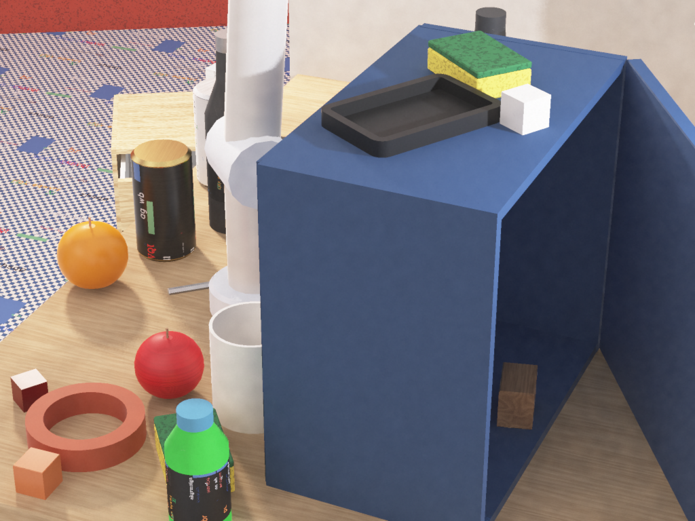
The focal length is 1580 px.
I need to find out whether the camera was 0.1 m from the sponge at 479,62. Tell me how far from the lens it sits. Maybe 1.35 m.
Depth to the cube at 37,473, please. 1.36 m from the camera.
